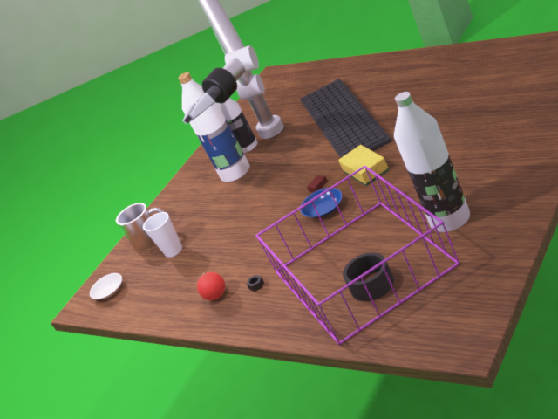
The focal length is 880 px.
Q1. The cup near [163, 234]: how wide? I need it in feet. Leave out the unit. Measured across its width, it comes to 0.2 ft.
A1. 0.2

